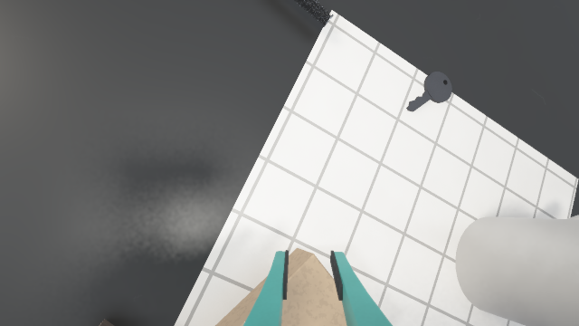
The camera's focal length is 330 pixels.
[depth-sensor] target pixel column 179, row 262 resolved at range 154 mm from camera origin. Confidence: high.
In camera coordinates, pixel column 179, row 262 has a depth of 154 mm.
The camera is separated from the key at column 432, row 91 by 210 mm.
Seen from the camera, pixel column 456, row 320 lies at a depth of 197 mm.
